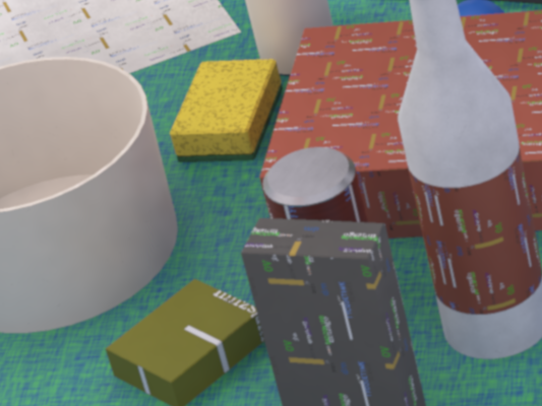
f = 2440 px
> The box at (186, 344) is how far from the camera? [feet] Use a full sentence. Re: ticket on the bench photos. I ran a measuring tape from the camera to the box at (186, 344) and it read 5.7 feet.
Seen from the camera, the box at (186, 344) lies at a depth of 5.7 feet.
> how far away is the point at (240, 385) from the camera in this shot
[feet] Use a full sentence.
The scene depth at the point at (240, 385) is 5.7 feet.
